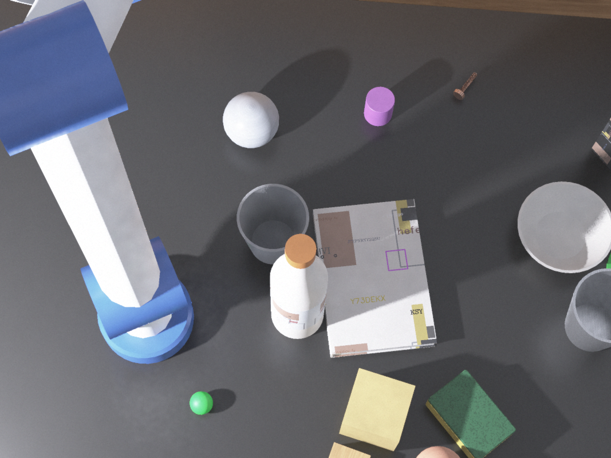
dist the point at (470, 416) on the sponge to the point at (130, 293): 0.399 m
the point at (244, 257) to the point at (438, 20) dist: 0.397 m
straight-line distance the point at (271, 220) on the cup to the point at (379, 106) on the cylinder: 0.187 m
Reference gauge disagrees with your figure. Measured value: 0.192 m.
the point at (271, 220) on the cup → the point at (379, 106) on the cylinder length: 0.192 m
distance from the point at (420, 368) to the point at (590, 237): 0.263 m
